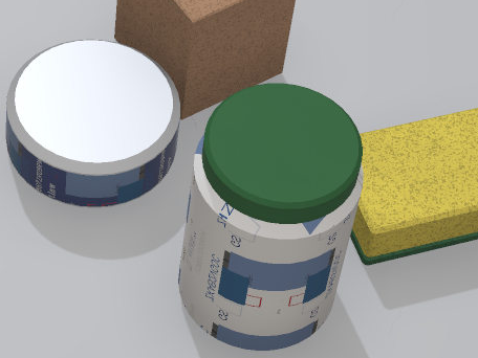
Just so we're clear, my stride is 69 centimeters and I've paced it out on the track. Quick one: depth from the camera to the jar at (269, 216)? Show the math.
Physical size ≈ 7.3 cm
Opposite edges: (189, 197), (349, 236)
Size in the image = sqrt((349 - 189)^2 + (236 - 197)^2) = 165 px
Focal length ≈ 1990 px
Distance from the camera = focal length * physical size / size in the image = 1990 * 7.3 / 165 = 88.0 cm
